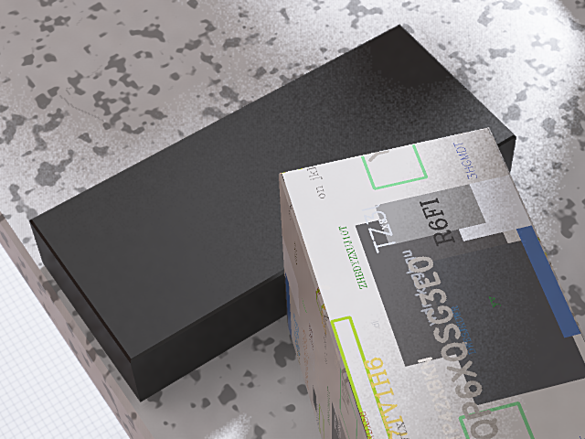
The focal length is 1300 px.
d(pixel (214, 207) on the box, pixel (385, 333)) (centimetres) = 11
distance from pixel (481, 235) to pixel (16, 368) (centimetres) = 115
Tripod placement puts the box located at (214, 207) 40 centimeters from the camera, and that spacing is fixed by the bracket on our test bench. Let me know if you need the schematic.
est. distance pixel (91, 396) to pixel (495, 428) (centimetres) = 112
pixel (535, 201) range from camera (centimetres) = 43
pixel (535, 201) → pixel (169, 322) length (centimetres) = 13
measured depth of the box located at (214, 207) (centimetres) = 40
